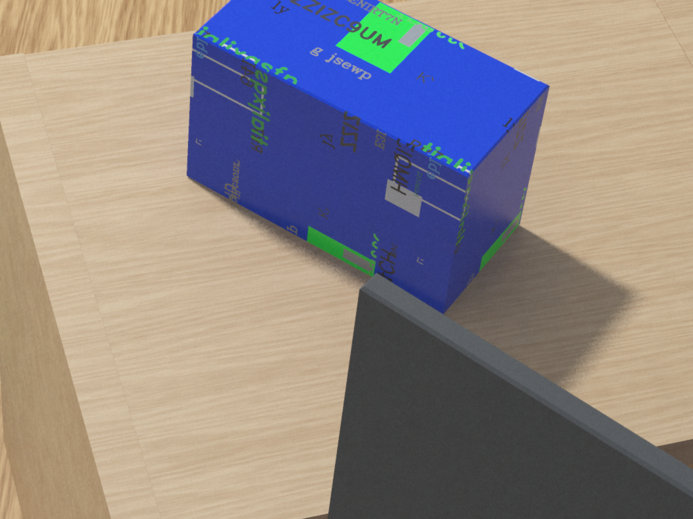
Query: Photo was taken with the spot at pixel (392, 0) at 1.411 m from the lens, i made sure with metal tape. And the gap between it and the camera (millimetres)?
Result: 1411
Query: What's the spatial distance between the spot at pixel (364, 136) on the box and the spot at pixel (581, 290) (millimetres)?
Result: 122
